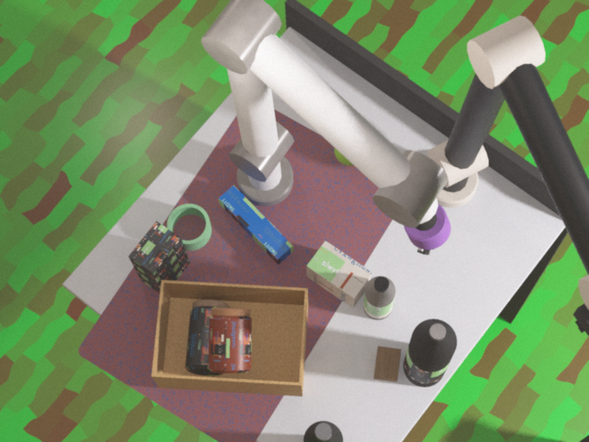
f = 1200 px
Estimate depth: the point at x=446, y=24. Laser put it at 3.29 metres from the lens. 3.29 metres
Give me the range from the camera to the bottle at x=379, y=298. approximately 2.11 metres
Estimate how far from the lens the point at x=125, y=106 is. approximately 3.23 metres
